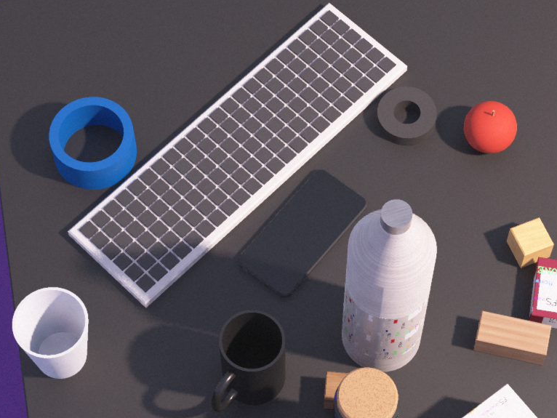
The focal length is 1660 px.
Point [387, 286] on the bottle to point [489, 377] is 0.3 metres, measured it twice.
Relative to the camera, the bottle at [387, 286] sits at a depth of 1.84 metres.
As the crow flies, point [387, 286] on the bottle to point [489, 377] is 0.3 metres.
